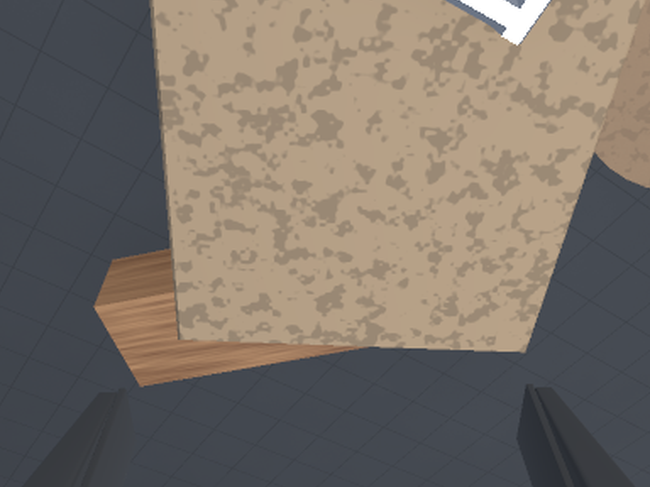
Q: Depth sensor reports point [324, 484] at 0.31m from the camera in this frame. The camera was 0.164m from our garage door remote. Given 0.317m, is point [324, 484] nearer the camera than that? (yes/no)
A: Yes.
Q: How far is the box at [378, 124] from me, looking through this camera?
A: In camera coordinates, the box at [378, 124] has a depth of 0.129m.
